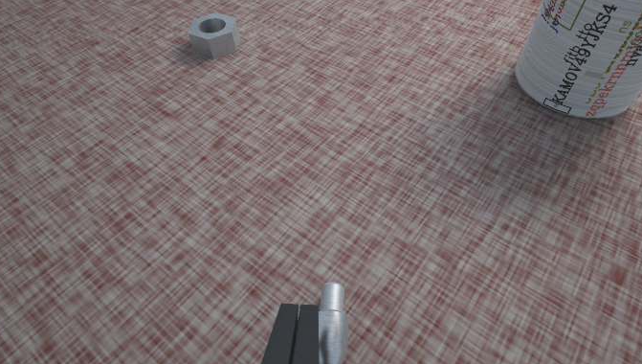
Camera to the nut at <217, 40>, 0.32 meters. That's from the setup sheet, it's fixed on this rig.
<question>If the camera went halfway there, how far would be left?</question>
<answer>It works out to 0.16 meters.</answer>
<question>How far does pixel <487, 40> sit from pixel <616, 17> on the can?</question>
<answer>I get 0.126 meters.</answer>
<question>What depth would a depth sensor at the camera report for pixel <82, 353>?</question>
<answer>Depth: 0.193 meters.</answer>
